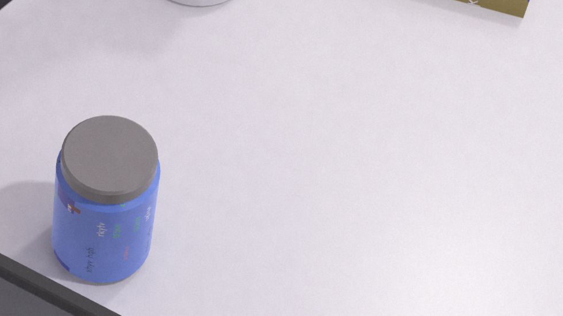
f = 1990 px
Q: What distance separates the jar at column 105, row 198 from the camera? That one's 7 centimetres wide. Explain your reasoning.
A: Actual span = 7.0 cm, as given
Edge pixels: (54, 192), (155, 205)
Apparent span = sqrt((155 - 54)**2 + (205 - 192)**2) = 102 px
Distance from the camera = focal length * actual span / apparent span = 1990 * 7.0 / 102 = 136.6 cm
